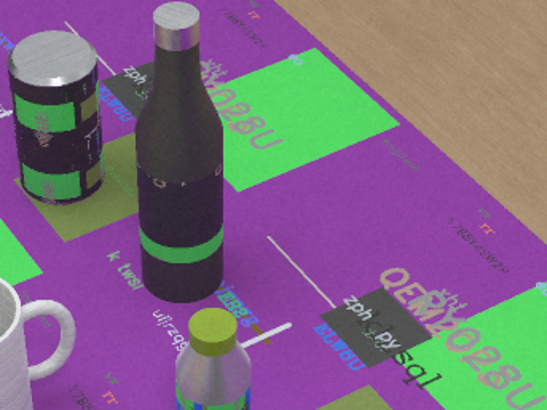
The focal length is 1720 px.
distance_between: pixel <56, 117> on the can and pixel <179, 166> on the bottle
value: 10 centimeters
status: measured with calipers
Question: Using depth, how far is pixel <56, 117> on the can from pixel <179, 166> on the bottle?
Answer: 10 centimeters

